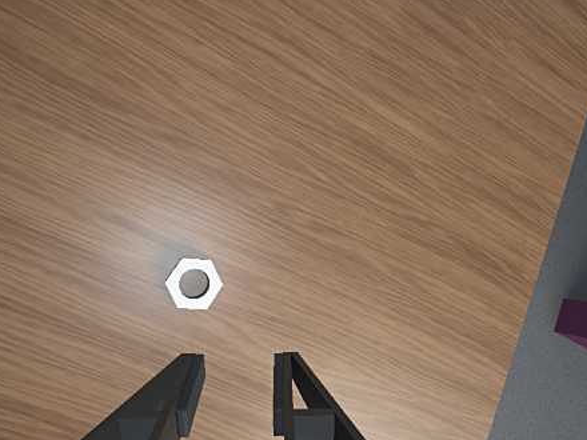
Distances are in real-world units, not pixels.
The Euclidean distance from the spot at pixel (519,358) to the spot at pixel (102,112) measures 65 in.
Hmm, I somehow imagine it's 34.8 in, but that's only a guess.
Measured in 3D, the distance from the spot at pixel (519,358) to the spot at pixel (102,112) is 65 in.
